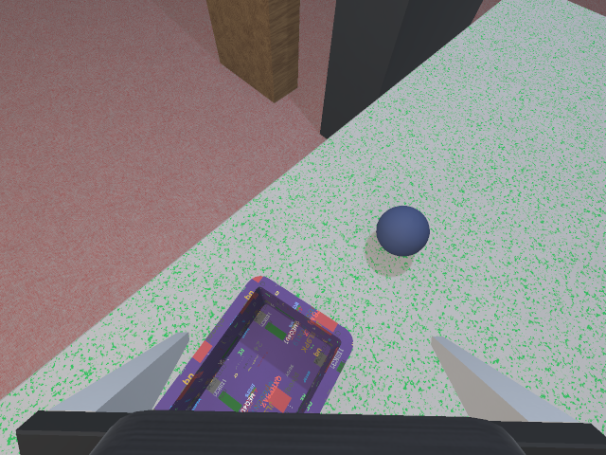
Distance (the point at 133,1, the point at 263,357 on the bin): 238 centimeters
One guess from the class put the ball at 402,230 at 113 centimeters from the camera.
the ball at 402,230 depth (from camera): 23 centimeters
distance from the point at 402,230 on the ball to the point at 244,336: 15 centimeters
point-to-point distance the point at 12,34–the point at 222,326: 238 centimeters
